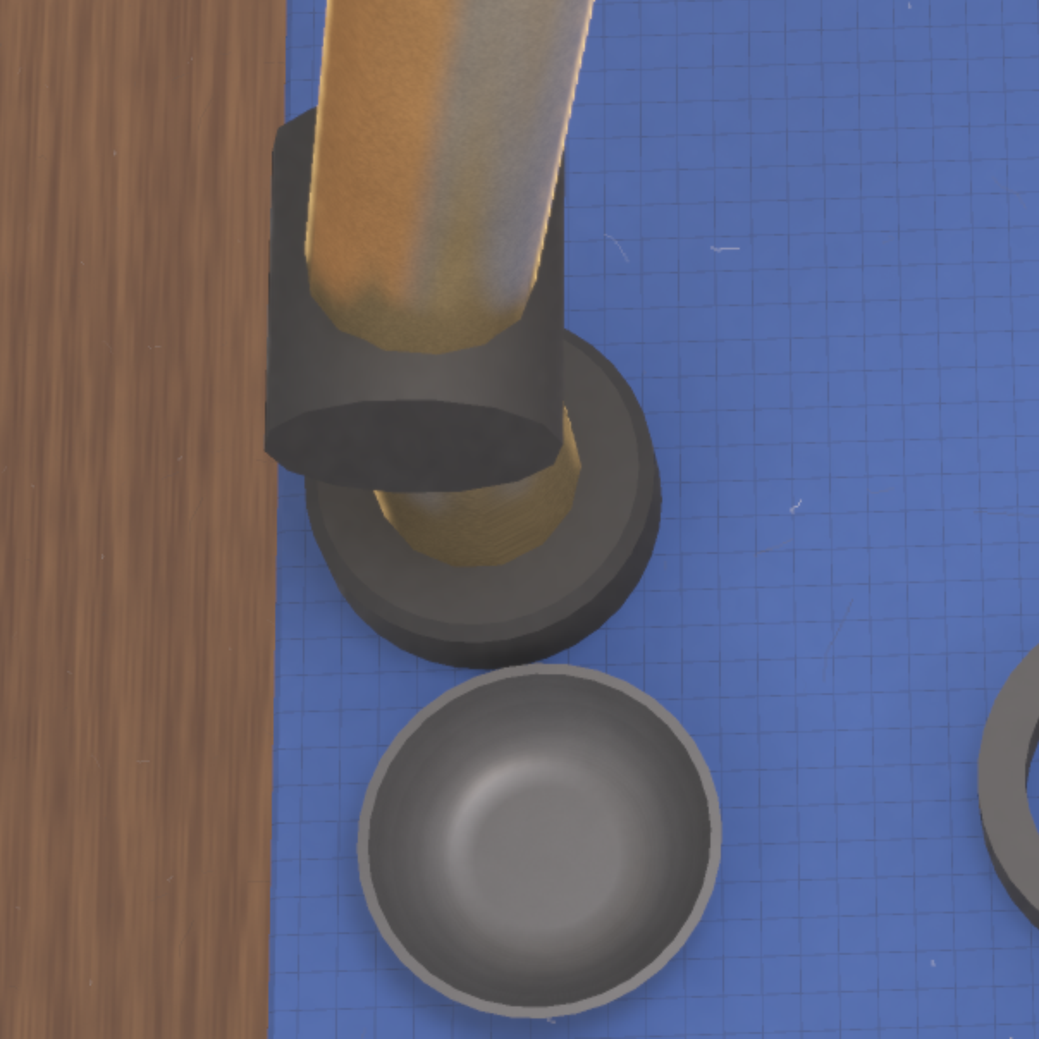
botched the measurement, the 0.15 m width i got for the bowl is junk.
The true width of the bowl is 0.1 m.
